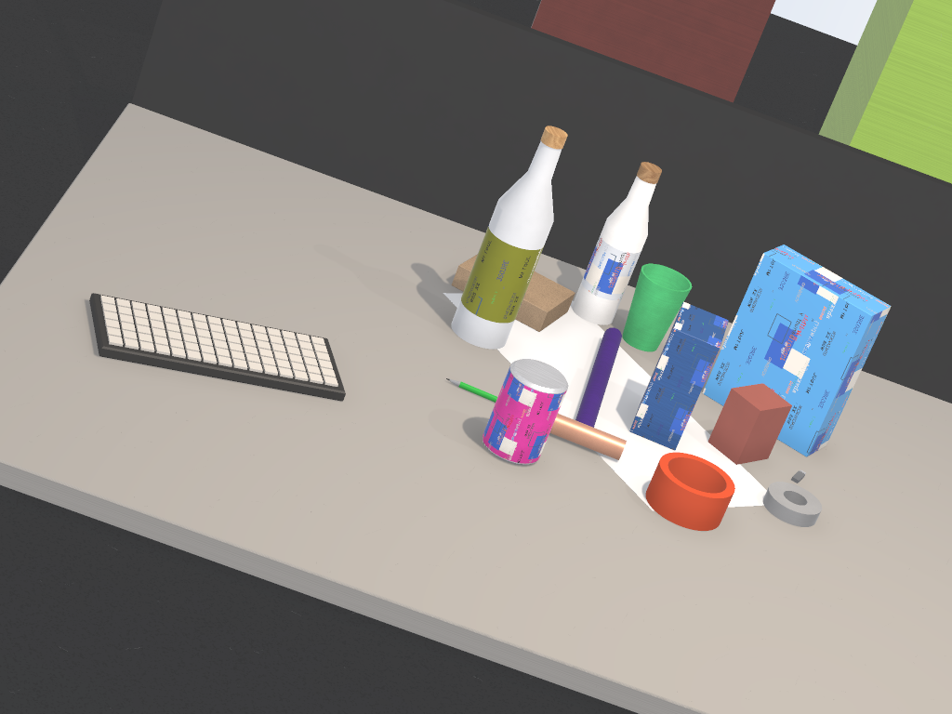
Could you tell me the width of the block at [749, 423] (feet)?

Approx. 0.3 feet.

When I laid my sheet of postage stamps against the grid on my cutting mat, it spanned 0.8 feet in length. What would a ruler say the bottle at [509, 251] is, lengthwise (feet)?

Approx. 1 foot.

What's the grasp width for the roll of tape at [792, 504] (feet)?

Approx. 0.2 feet.

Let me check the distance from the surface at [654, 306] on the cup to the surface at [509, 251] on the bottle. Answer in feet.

Approx. 0.9 feet.

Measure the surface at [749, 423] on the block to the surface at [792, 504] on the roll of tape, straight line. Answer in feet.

Approx. 0.4 feet.

